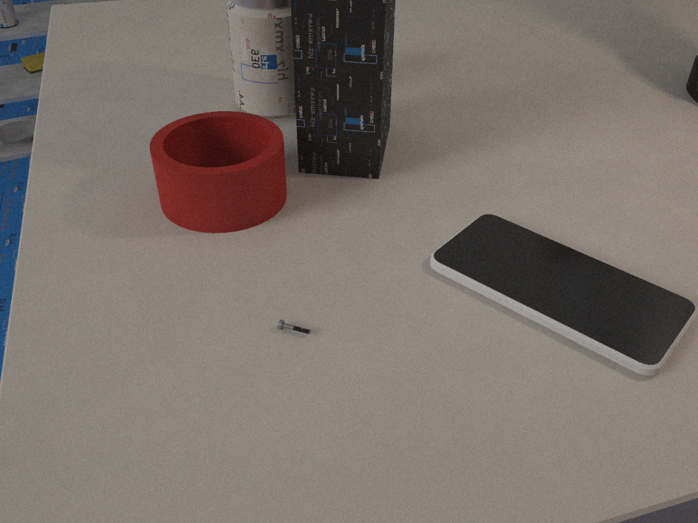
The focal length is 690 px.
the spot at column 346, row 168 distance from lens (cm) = 54.3
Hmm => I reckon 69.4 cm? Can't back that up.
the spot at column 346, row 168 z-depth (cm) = 54.3
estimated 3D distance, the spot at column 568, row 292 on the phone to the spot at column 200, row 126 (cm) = 29.5
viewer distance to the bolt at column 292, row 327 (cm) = 40.6
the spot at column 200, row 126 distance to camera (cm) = 52.3
